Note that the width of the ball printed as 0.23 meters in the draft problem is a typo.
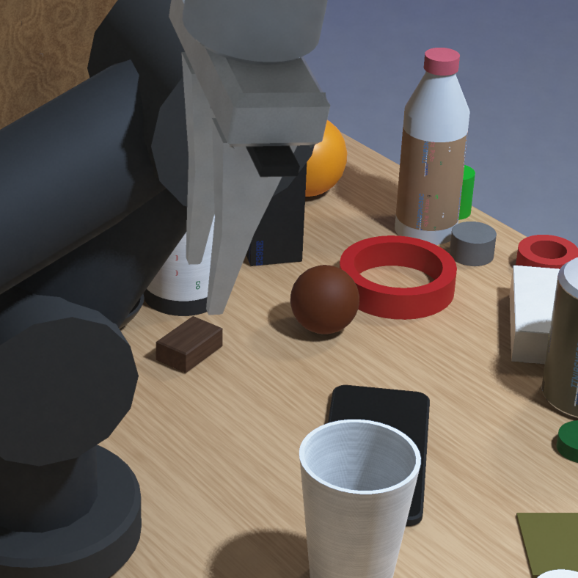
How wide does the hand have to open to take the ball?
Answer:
0.06 meters.
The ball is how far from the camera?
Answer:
1.3 meters.
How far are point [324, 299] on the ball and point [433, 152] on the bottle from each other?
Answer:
0.2 meters.
